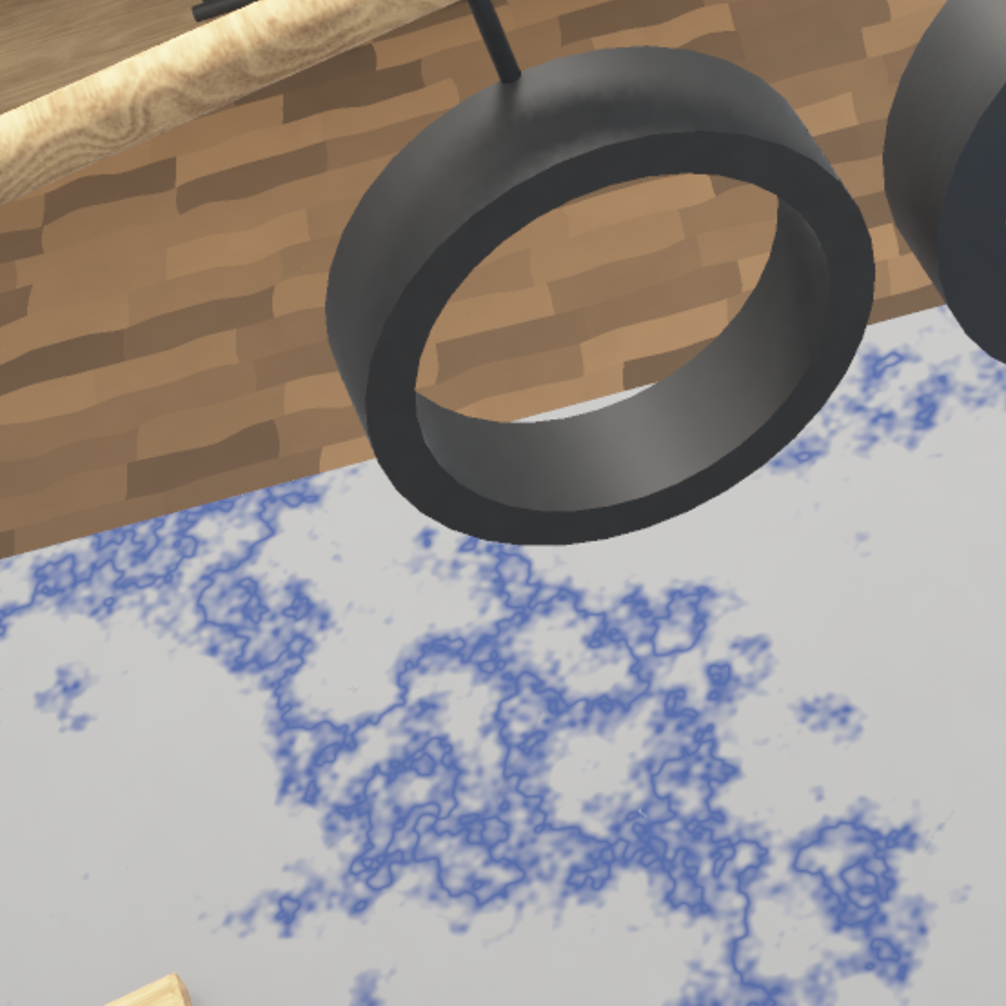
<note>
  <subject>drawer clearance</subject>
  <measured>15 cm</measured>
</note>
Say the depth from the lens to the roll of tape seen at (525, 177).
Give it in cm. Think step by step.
Real span ≈ 8.9 cm
Edges: (362, 420), (832, 167)
Apparent span = √((832 - 362)² + (420 - 167)²) = 534 px
Focal length ≈ 2840 px
Distance from the camera = focal length × real span / apparent span = 2840 × 8.9 / 534 = 47.3 cm
